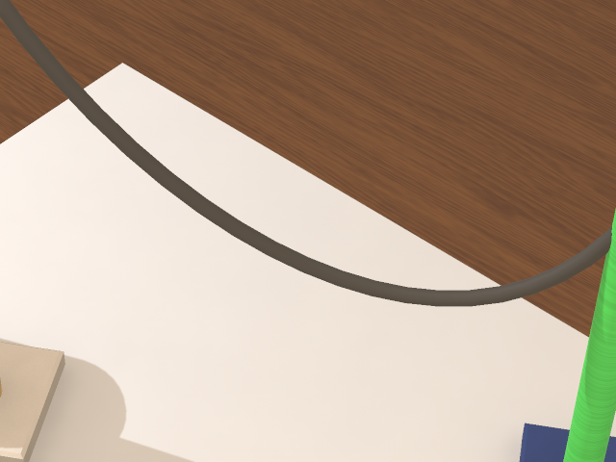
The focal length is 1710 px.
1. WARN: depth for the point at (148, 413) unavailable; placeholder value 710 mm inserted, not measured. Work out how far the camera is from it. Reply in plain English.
About 972 mm.
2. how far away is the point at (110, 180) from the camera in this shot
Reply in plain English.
Looks like 1110 mm.
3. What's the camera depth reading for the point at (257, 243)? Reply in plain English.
Maybe 834 mm.
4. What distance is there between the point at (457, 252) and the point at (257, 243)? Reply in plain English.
The distance is about 1230 mm.
